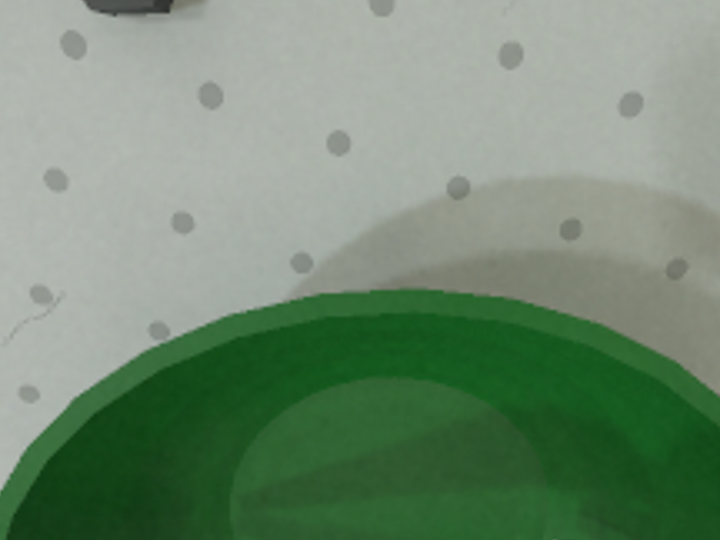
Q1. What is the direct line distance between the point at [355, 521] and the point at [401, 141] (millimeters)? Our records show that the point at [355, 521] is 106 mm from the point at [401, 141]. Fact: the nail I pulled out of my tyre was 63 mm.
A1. 106 mm

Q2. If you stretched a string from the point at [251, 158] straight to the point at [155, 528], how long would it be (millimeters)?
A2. roughly 97 mm

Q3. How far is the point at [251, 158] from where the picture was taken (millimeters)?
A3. roughly 147 mm

